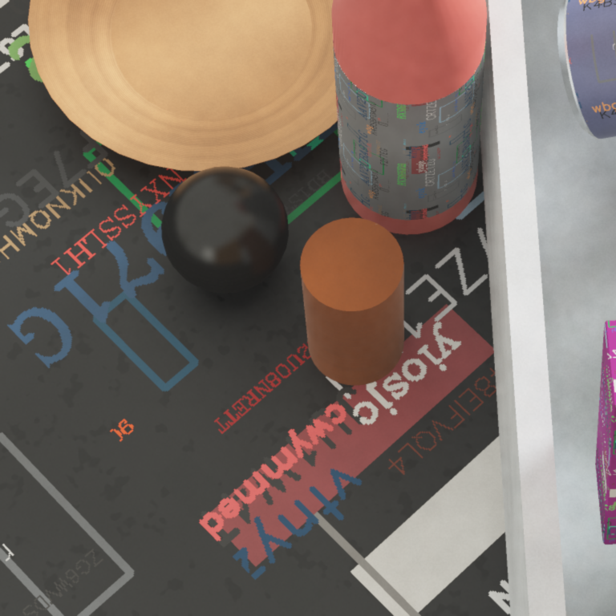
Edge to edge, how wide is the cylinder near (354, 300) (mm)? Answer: 42 mm.
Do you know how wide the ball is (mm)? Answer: 55 mm.
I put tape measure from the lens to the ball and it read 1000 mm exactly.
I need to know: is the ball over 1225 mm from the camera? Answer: No.
